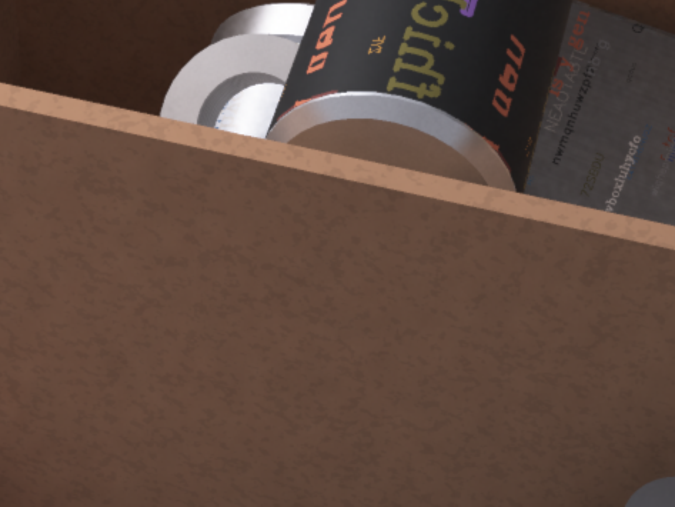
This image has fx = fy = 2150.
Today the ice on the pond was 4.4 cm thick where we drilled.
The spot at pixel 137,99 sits 78.1 cm from the camera.
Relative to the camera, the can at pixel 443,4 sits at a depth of 53.5 cm.
